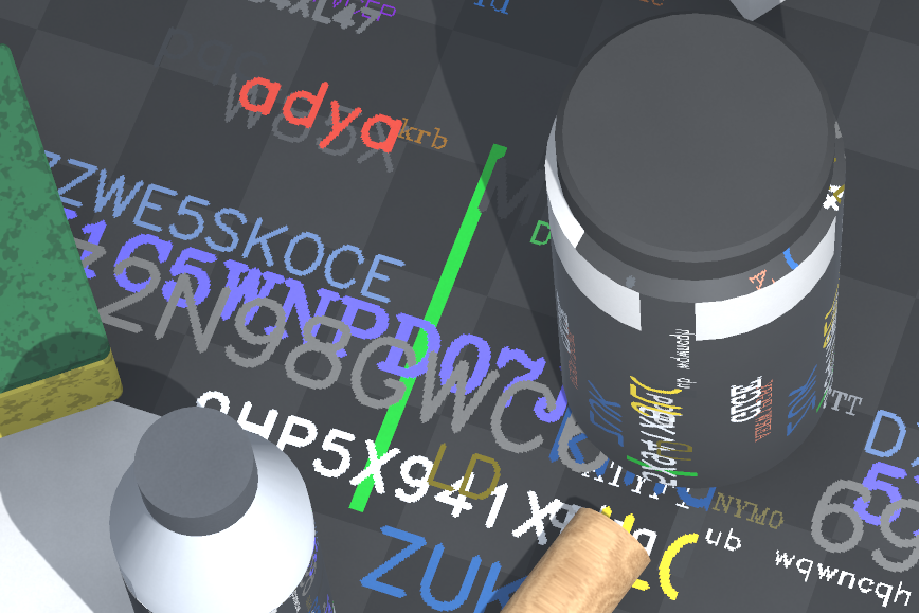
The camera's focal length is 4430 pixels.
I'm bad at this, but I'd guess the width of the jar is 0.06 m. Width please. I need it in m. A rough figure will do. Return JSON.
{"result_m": 0.08}
